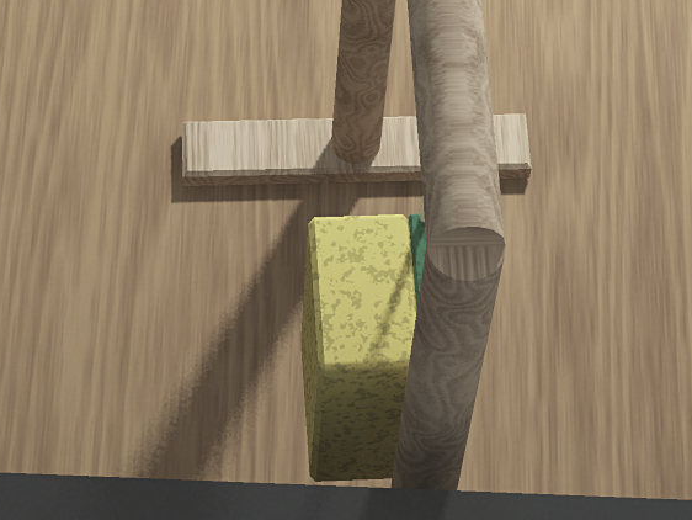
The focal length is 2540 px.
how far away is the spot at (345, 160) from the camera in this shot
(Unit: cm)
116.8
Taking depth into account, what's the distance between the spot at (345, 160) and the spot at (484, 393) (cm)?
12.8
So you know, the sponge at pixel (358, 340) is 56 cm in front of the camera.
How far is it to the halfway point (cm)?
28
